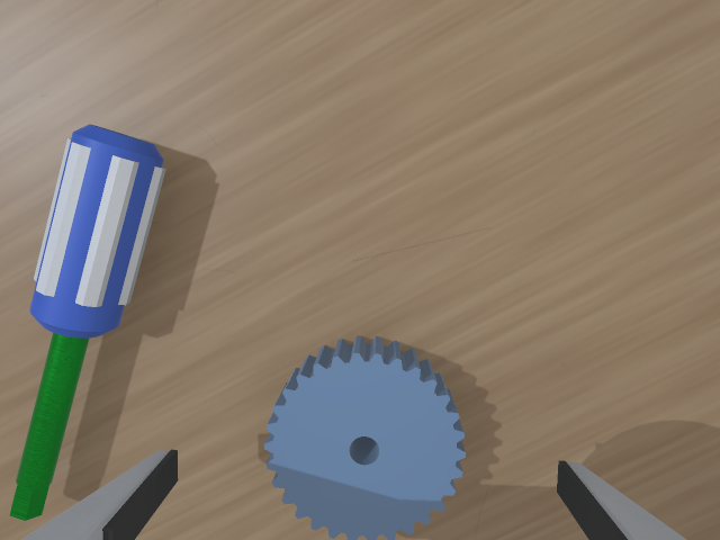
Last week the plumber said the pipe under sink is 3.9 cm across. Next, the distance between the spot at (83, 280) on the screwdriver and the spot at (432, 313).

Just about 9 cm.

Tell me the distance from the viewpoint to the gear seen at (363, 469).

Somewhere near 13.5 cm.

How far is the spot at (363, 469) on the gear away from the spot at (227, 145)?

Estimated: 9.3 cm.

